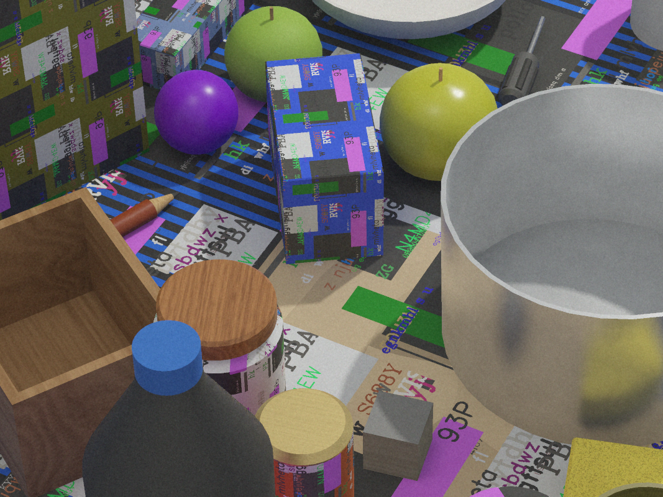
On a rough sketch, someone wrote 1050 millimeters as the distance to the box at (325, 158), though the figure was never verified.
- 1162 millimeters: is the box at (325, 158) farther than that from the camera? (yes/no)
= Yes.
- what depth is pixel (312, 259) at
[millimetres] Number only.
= 1433
